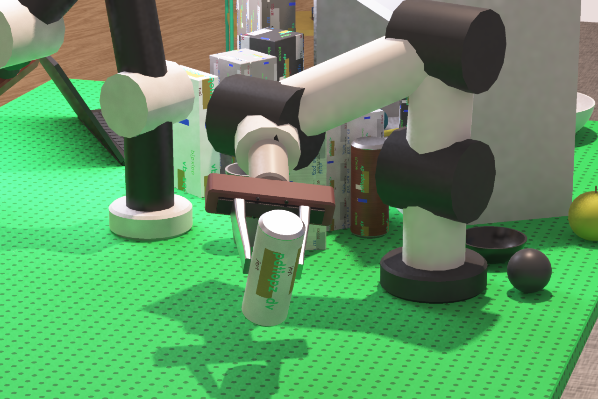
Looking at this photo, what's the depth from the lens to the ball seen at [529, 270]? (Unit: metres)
2.3
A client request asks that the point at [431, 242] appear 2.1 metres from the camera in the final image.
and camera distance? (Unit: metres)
2.3
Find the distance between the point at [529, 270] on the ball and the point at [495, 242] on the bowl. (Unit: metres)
0.2
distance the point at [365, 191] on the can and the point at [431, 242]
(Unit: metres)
0.2
